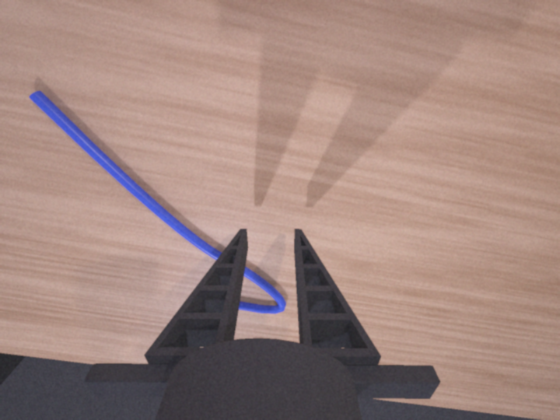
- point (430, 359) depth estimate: 9.7 in
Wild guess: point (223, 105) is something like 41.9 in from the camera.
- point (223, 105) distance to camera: 5.4 in
